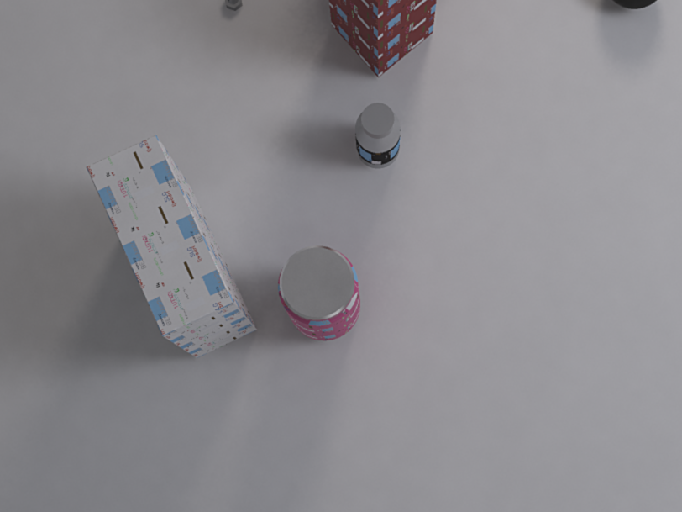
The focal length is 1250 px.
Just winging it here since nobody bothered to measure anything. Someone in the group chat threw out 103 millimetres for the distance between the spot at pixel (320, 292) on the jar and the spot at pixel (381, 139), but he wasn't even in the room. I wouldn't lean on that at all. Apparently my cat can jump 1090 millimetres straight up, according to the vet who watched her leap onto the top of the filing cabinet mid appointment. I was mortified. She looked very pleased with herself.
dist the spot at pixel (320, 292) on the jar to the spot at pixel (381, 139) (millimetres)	171
